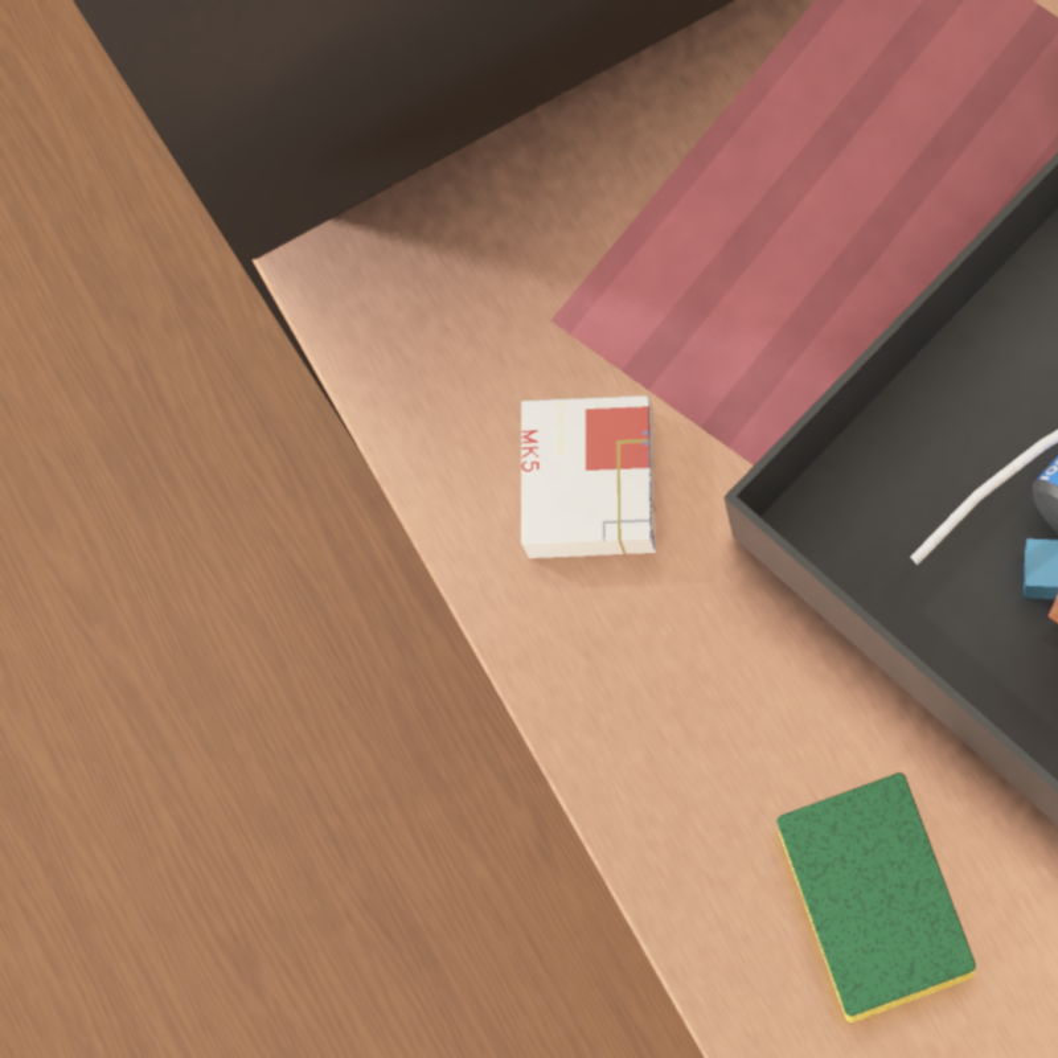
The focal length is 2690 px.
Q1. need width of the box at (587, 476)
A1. I'd put it at 0.07 metres.

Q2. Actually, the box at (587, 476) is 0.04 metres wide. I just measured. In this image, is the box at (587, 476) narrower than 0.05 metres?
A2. Yes

